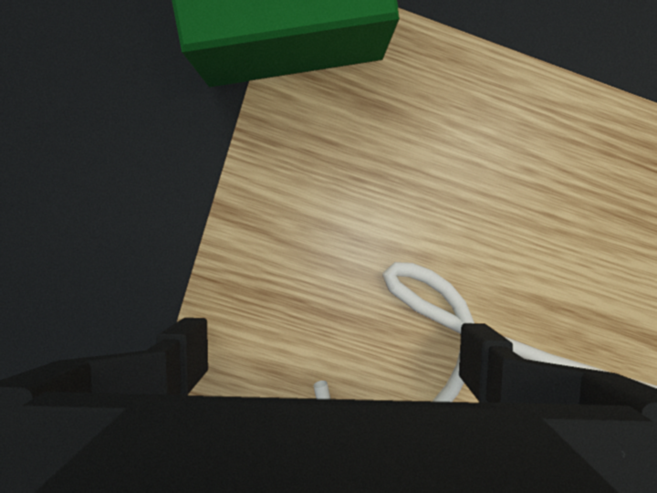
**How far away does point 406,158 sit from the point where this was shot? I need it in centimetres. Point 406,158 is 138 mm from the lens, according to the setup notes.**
That's 13.8 centimetres.

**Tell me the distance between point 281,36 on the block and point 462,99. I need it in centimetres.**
It comes to 7.8 centimetres.

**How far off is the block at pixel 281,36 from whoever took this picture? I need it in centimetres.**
10.5 centimetres from the camera.

